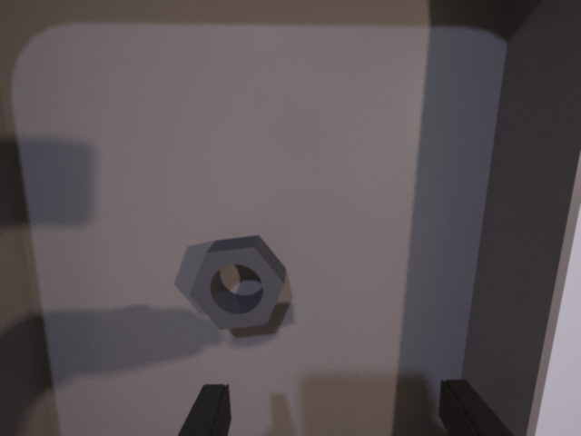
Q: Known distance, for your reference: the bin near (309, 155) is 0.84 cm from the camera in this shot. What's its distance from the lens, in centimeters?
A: About 17.1 cm, going by the photo. Is 0.84 cm a typo?
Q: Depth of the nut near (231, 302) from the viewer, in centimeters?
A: It's about 17.7 cm away.
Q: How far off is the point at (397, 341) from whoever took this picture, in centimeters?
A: Depth: 19.1 cm.
